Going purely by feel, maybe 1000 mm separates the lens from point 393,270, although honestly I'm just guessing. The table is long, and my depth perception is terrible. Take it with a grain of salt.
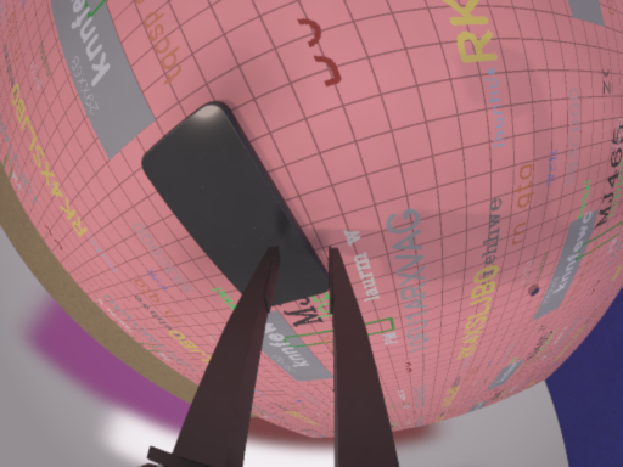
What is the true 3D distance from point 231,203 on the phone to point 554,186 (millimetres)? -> It comes to 244 mm.
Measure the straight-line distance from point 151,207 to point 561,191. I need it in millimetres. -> Straight line: 330 mm.
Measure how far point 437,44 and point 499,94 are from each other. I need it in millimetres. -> Close to 49 mm.
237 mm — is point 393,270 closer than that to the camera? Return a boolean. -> True
